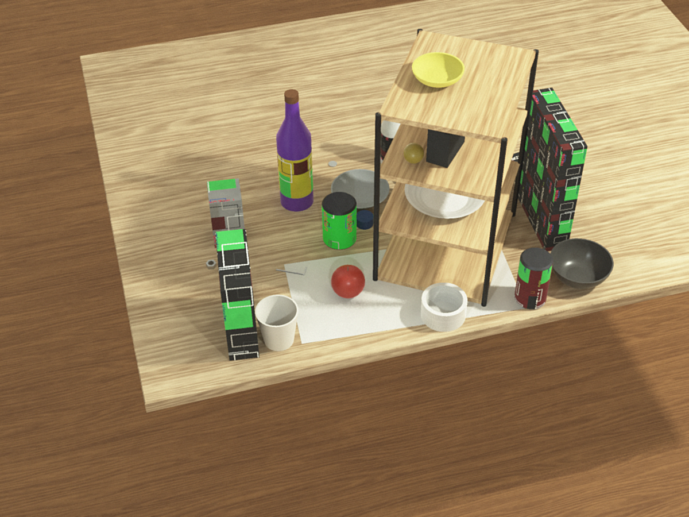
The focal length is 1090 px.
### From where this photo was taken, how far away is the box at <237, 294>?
2.02 m

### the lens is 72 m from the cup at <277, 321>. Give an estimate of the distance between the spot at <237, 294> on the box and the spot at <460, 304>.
0.49 m

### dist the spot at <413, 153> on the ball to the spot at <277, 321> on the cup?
0.44 m

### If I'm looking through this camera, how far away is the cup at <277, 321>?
That 72 m doesn't fit this picture. I'd estimate 2.19 m.

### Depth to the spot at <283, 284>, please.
2.29 m

